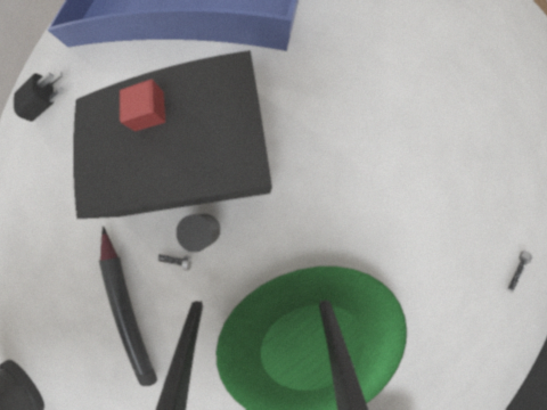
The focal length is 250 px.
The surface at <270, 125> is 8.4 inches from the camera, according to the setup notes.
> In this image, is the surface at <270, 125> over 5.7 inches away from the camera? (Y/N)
Y.
